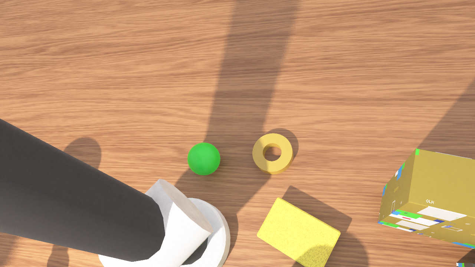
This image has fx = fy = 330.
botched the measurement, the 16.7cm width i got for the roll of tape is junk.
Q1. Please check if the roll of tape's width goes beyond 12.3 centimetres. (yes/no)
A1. No.

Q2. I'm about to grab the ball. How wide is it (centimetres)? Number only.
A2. 5.4

